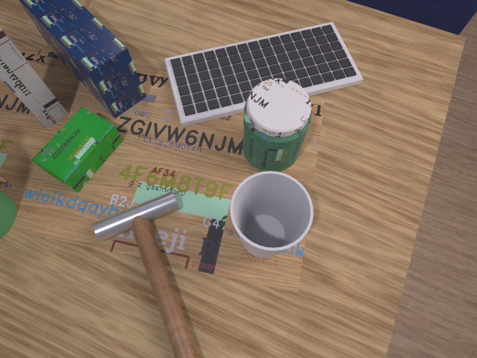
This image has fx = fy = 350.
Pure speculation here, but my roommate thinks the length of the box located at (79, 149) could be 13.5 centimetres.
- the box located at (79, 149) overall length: 10.3 centimetres
